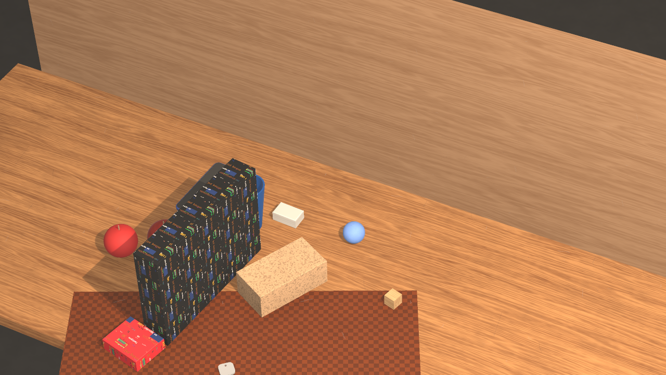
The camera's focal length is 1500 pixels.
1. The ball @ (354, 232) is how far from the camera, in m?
I'd estimate 2.84 meters.
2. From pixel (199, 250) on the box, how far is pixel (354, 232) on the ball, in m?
Approximately 0.34 meters.
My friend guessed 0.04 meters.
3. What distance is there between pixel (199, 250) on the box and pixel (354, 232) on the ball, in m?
It's about 0.34 meters.
